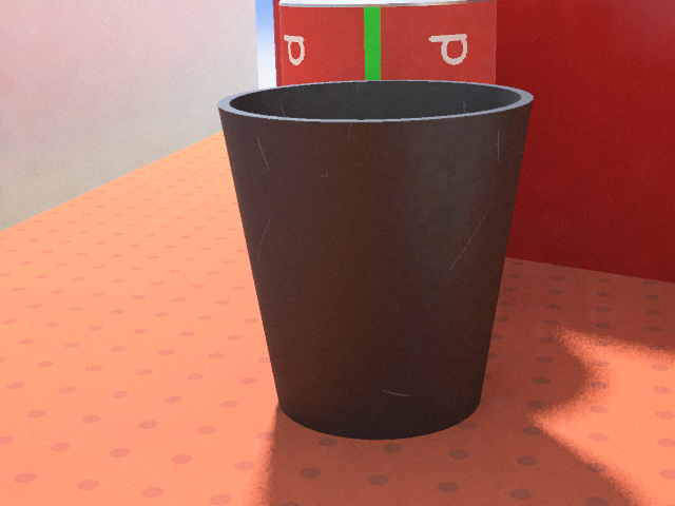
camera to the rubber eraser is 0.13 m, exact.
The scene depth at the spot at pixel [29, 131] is 0.724 m.
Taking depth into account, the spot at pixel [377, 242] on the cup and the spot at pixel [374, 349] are 0.029 m apart.
